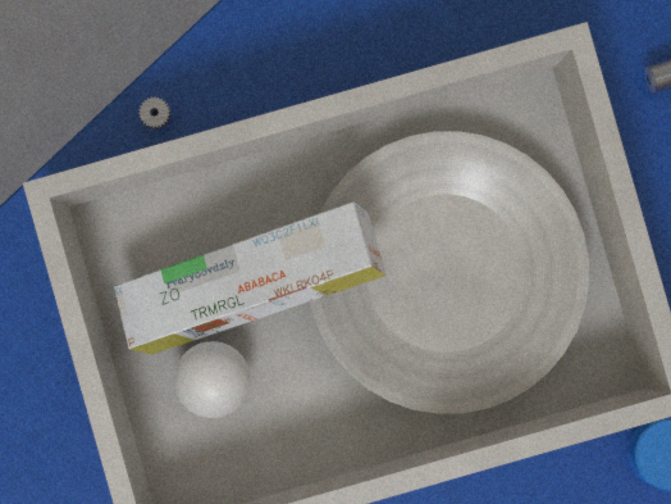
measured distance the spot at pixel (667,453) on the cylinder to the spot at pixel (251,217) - 329 mm
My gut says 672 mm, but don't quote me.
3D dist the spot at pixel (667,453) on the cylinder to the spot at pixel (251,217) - 329 mm
